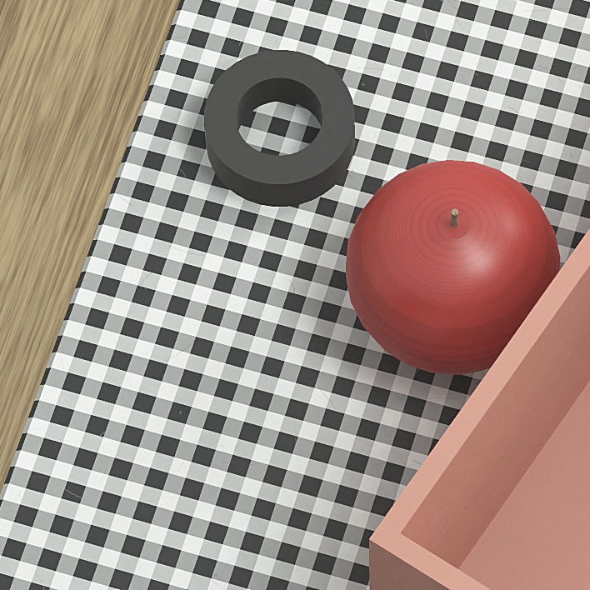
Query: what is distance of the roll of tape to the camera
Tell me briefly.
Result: It's about 1.49 metres away.
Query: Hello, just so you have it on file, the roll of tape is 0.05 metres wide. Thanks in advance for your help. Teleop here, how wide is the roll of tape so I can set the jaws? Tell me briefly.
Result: 0.05 metres wide.
